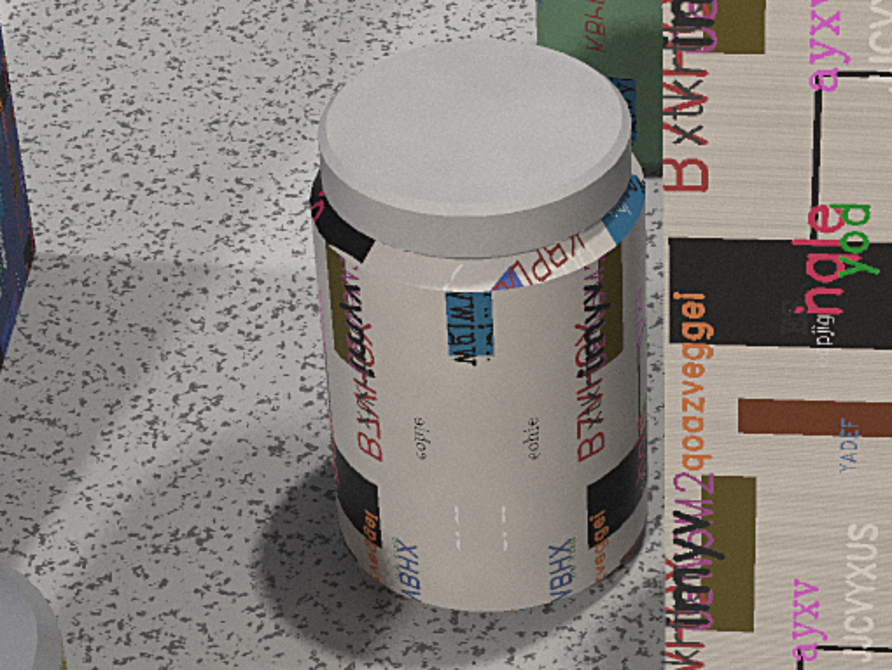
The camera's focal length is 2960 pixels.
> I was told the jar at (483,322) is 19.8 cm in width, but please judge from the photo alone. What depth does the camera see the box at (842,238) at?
Roughly 44.9 cm.
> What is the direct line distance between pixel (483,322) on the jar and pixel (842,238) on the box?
Roughly 21.1 cm.
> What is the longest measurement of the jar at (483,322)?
About 13.5 cm.
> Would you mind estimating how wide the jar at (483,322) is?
Maybe 7.4 cm.
